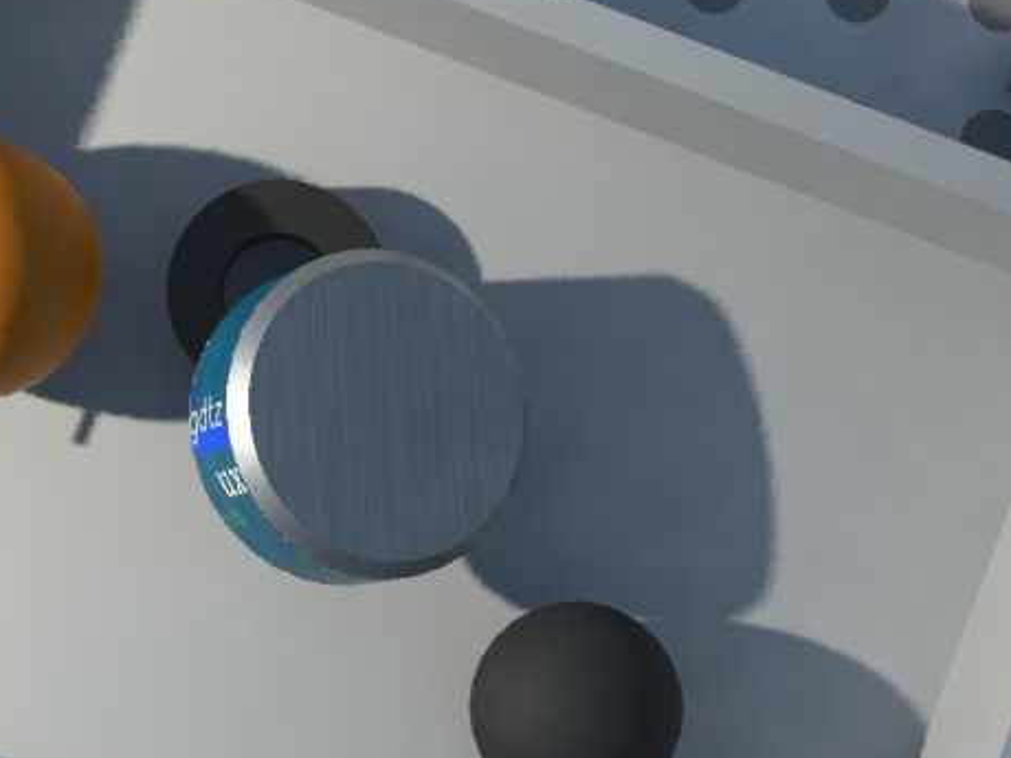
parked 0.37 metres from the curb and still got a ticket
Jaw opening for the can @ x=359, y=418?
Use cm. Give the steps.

Depth ~ 60.4 cm
Edges: (209, 498), (511, 346)
Apparent size = sqrt((511 - 209)**2 + (498 - 346)**2) = 338 px
Focal length ~ 2340 px
Real size = depth * apparent size / focal length = 60.4 * 338 / 2340 = 8.7 cm
